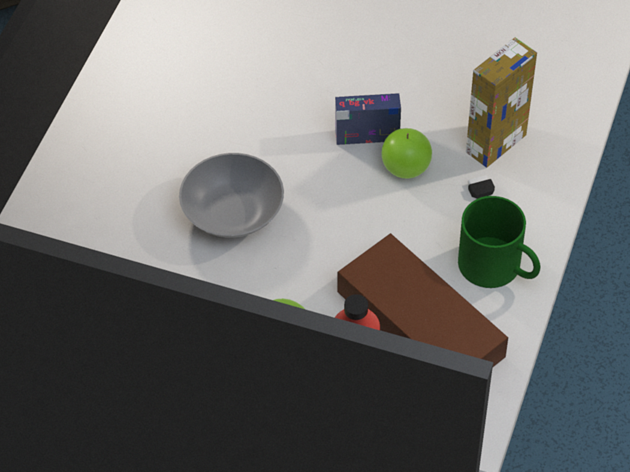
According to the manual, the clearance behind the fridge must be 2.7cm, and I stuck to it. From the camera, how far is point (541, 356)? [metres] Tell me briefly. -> About 3.35 metres from the camera.
